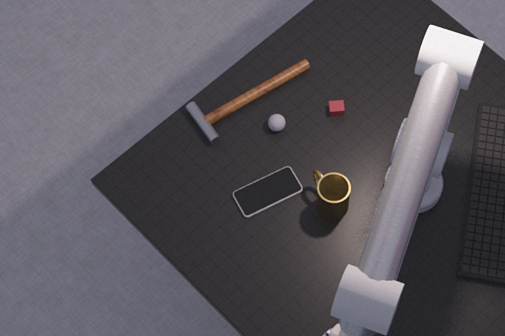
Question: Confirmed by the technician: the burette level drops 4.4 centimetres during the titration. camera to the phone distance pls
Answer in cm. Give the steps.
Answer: Physical size ≈ 7.0 cm
Opposite edges: (261, 178), (274, 205)
Size in the image = √((274 - 261)² + (205 - 178)²) = 30 px
Focal length ≈ 1030 px
Distance from the camera = focal length · physical size / size in the image = 1030 · 7.0 / 30 = 240.3 cm
